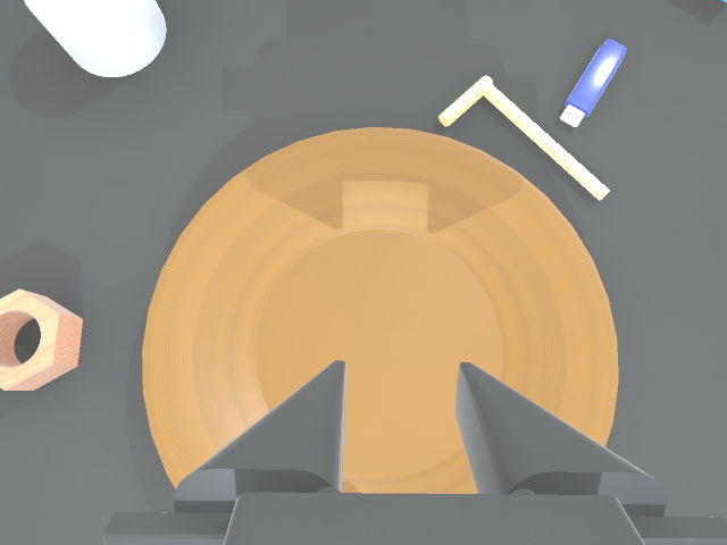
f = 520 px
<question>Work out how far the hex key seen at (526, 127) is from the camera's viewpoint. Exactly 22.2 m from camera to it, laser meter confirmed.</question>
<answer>22.2 m can't be right. It looks like about 22.2 centimetres.</answer>
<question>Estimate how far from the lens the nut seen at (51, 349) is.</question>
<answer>About 19 centimetres</answer>
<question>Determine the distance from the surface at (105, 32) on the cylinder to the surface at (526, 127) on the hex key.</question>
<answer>About 17.5 centimetres</answer>
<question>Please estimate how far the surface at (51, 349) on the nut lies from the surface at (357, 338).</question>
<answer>About 11.2 centimetres</answer>
